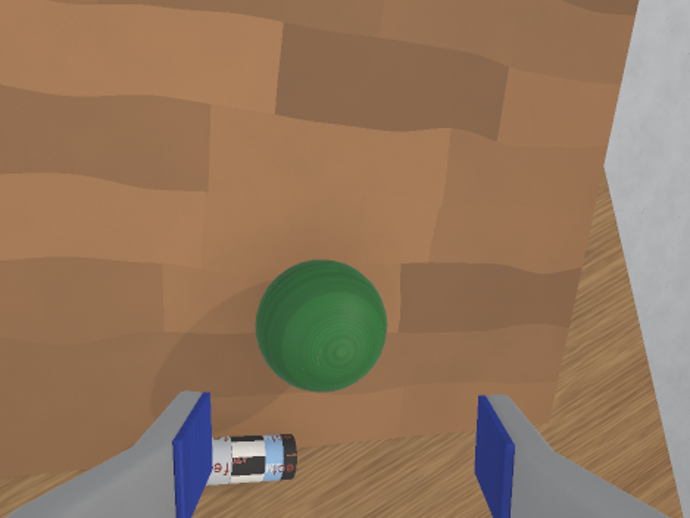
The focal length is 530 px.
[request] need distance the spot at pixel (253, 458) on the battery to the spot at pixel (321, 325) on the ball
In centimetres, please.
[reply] Looks like 8.8 cm.
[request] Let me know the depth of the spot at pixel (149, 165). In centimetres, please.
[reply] Depth: 21.8 cm.
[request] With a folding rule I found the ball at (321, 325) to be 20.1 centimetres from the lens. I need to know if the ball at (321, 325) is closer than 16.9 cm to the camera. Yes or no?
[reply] No.
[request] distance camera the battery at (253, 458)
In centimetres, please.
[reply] 24.7 cm from the camera.
